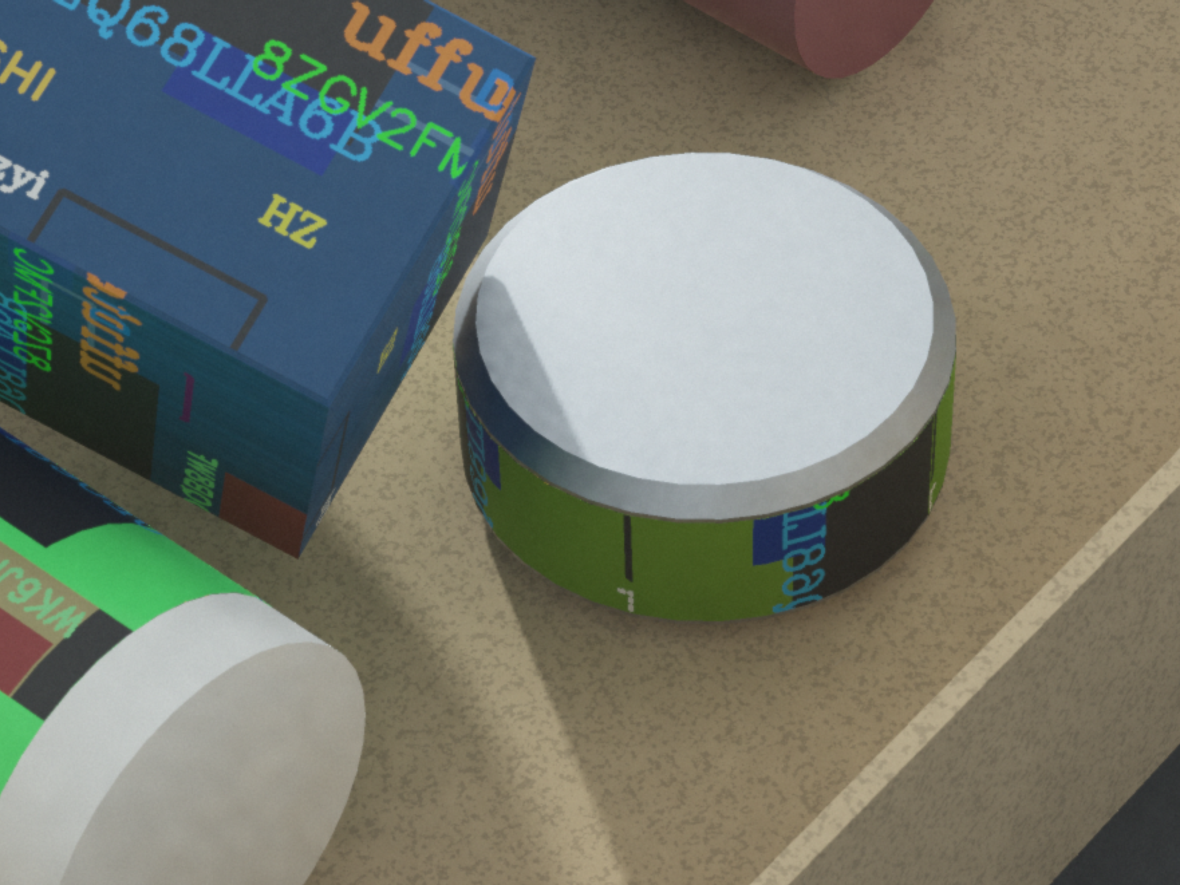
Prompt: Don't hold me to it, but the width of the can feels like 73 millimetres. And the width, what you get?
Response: approximately 83 millimetres

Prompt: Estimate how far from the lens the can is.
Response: approximately 670 millimetres

